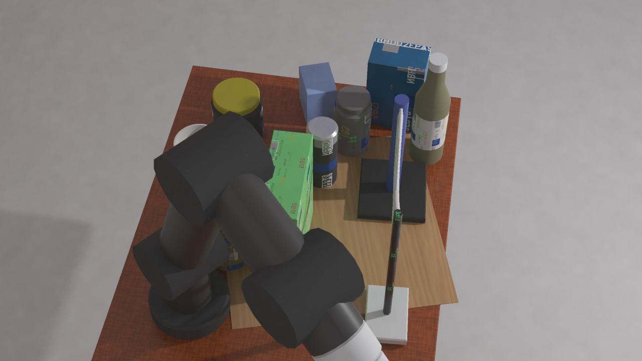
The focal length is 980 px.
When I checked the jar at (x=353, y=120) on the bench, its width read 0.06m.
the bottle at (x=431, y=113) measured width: 0.06m
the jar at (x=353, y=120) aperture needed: 0.06m
